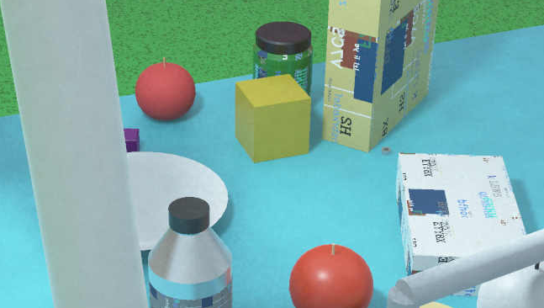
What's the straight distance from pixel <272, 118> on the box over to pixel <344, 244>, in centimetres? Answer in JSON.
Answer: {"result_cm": 17}
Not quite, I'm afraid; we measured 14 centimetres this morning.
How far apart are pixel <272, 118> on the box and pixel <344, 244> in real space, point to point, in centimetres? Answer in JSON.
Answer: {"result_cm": 14}
